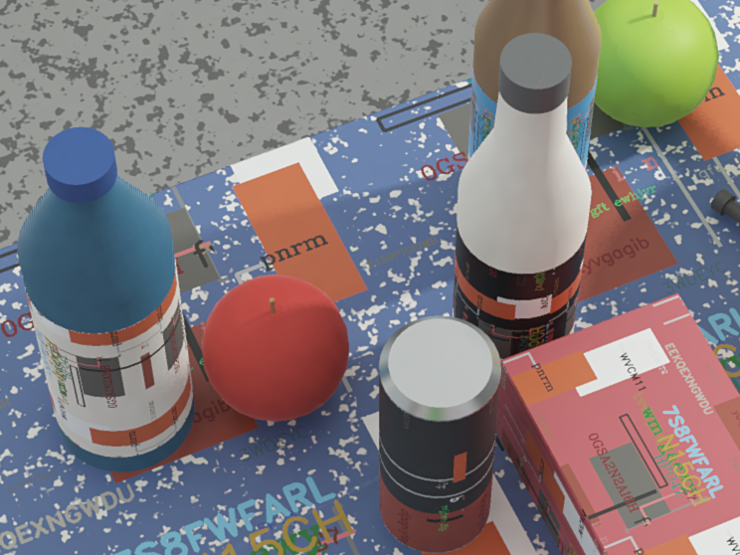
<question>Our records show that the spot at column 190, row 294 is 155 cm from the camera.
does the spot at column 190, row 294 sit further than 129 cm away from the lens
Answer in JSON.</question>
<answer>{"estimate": true}</answer>
